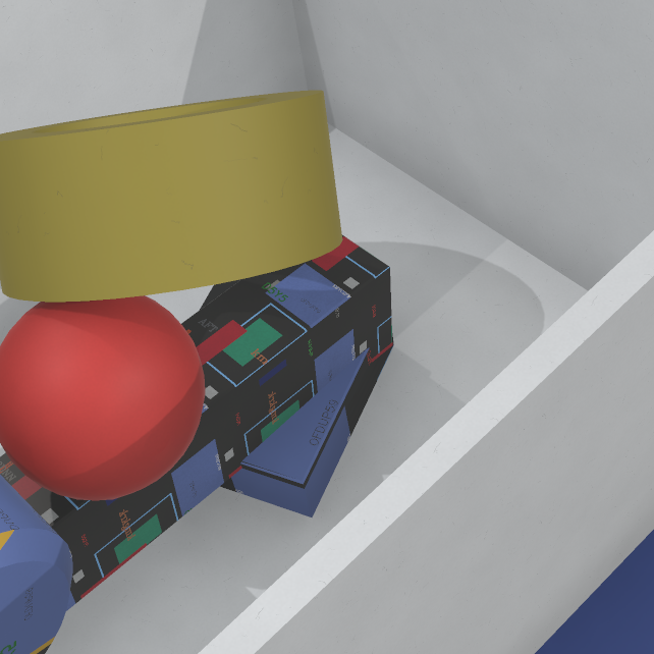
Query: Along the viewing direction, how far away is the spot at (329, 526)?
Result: 48.5cm.
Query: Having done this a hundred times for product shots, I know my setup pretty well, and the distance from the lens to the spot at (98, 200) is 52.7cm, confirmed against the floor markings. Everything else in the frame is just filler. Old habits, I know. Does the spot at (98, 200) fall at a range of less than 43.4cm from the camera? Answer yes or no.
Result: No.
